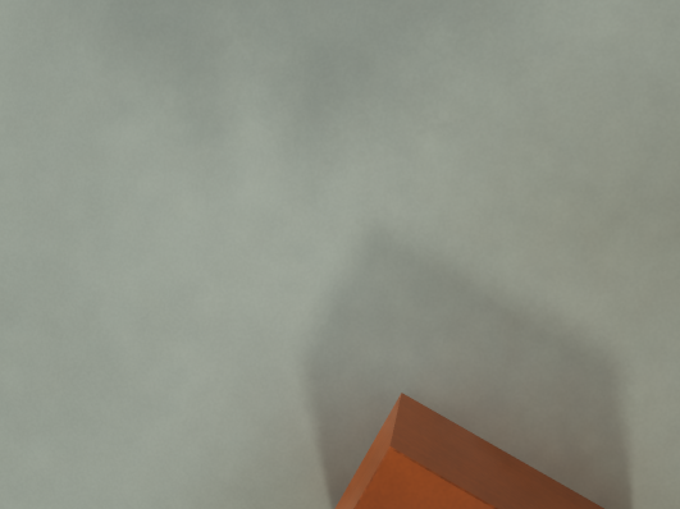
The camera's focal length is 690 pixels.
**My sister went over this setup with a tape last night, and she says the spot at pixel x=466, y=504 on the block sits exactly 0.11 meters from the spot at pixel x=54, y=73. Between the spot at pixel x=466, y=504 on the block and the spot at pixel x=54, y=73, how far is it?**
0.11 meters

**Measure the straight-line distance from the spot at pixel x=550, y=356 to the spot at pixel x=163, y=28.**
about 0.095 meters

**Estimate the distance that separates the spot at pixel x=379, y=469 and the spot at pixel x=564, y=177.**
about 0.061 meters

